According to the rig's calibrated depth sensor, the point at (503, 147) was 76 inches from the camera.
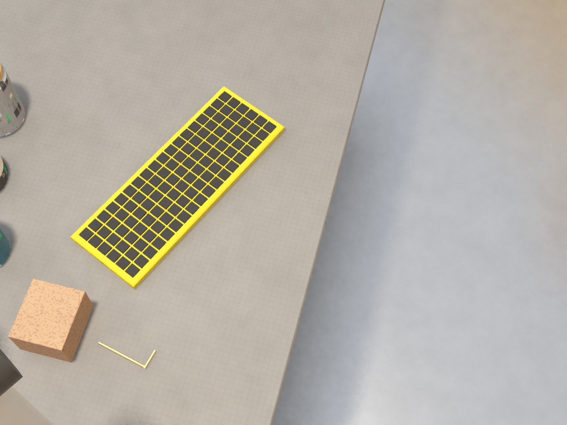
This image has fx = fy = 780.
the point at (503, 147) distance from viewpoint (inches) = 76
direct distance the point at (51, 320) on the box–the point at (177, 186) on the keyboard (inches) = 10.8
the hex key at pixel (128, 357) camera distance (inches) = 41.9
